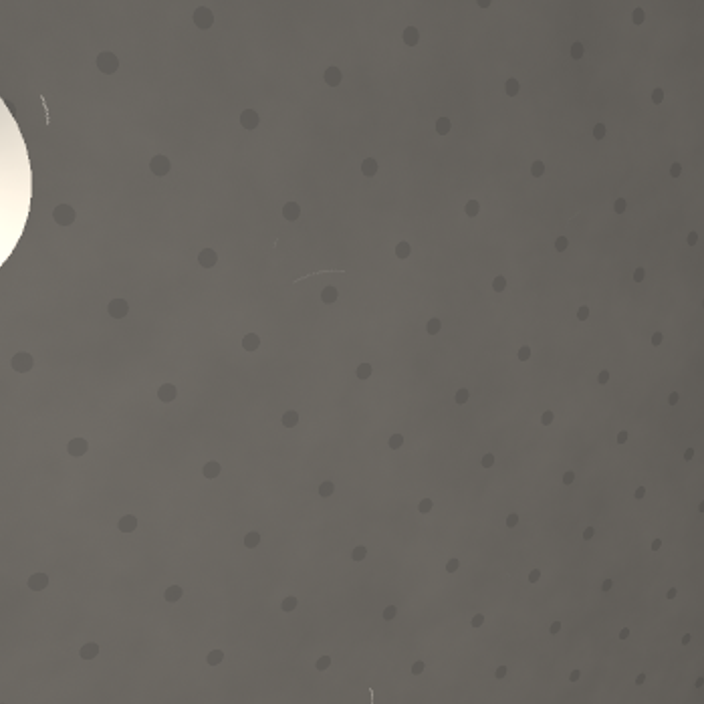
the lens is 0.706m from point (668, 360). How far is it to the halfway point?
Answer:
0.353m.
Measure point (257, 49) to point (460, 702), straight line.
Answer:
0.51m.
